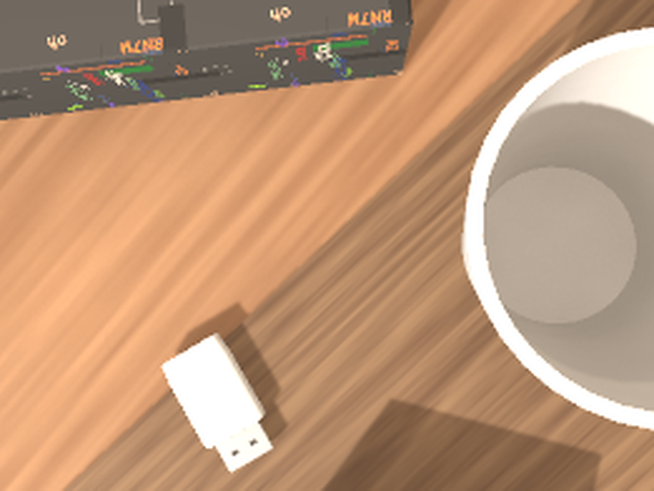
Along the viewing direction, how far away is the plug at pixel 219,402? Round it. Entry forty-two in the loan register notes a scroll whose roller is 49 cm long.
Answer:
About 28 cm.
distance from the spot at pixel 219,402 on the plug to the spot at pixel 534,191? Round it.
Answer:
About 11 cm.
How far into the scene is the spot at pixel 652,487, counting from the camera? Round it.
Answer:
About 28 cm.
